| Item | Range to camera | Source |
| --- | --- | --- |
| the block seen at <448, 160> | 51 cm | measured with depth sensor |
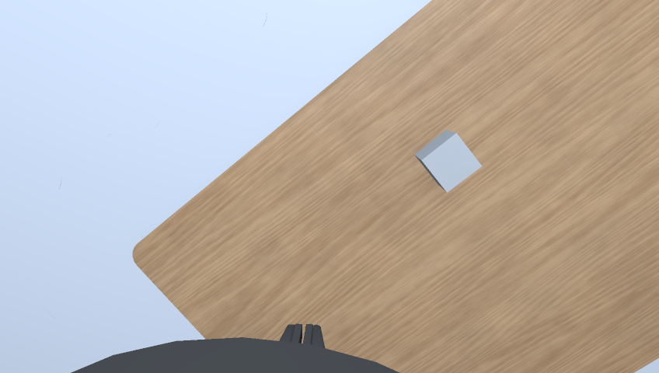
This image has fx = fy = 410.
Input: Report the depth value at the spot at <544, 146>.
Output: 55 cm
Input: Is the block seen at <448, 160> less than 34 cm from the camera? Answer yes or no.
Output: no
